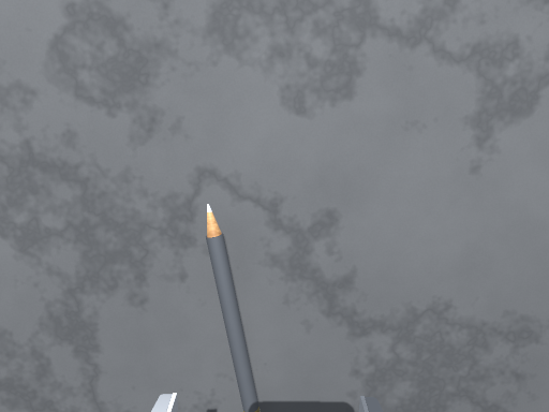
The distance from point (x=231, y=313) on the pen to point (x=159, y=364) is 54 mm.
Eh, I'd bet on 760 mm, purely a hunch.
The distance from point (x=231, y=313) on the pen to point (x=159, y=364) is 54 mm.
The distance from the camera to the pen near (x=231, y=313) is 207 mm.
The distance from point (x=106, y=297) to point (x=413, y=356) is 169 mm.
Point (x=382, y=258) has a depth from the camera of 212 mm.
